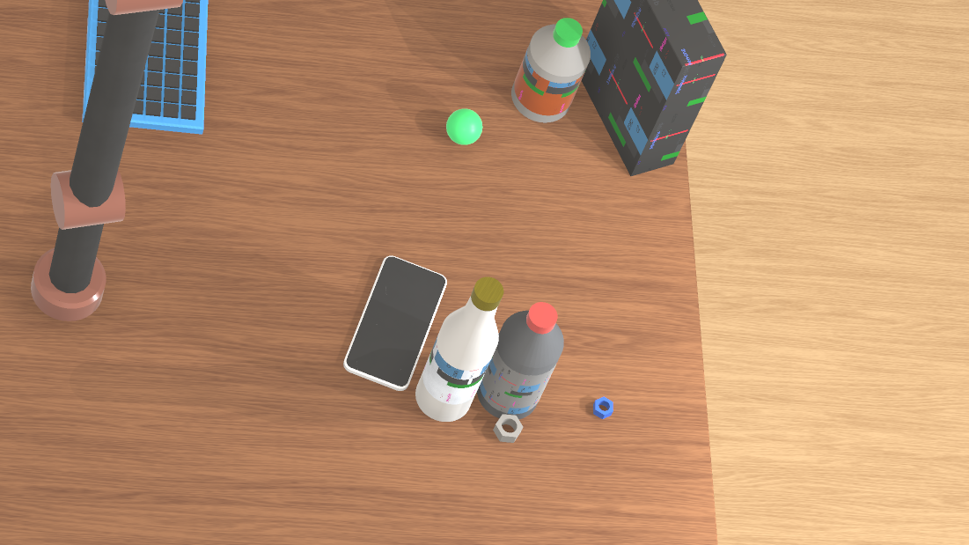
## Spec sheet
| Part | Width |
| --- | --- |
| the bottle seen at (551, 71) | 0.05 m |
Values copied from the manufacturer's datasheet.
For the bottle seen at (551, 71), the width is 0.05 m.
